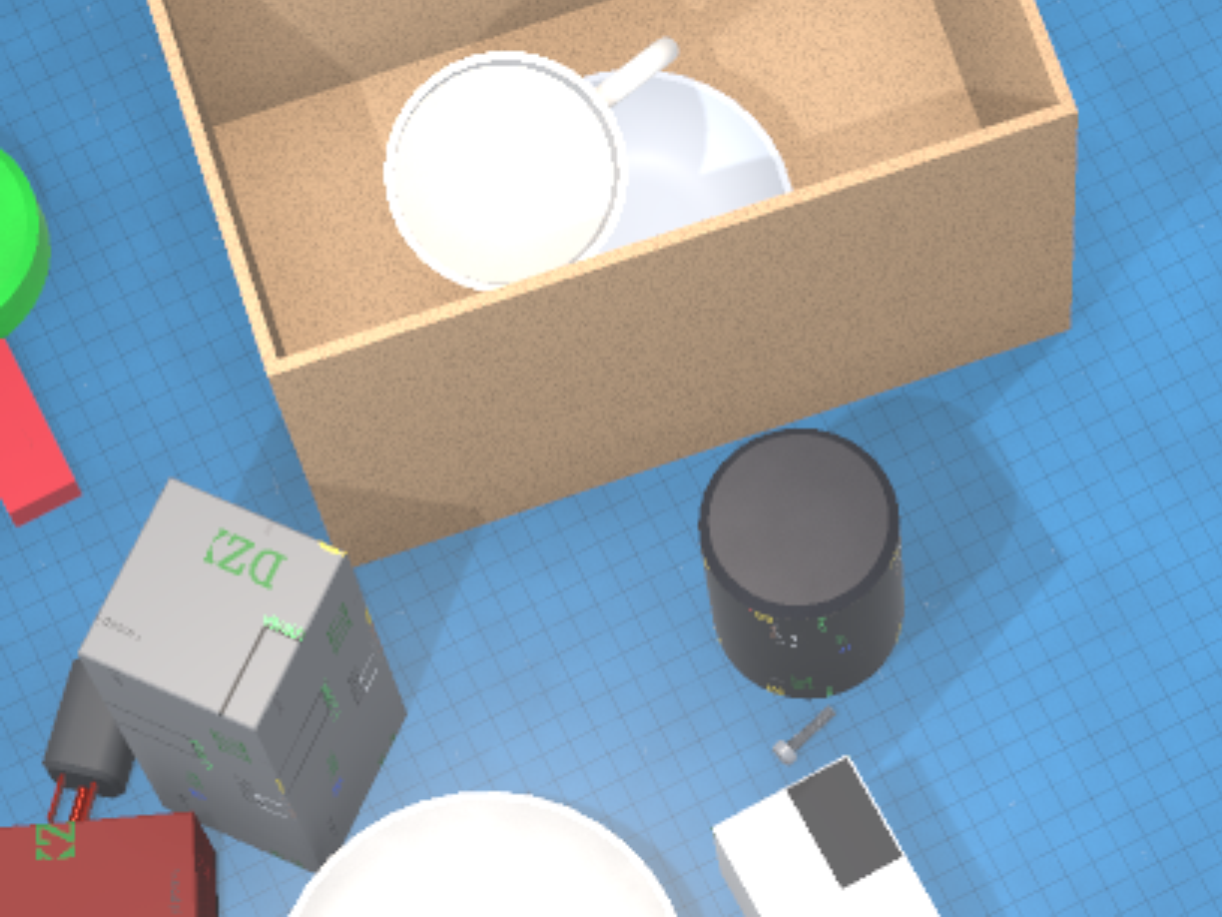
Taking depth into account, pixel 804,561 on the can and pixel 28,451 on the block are 0.33 m apart.
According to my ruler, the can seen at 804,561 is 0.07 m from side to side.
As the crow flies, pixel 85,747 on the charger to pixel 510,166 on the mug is 0.27 m.
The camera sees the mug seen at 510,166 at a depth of 1.99 m.
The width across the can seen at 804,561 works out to 0.07 m.
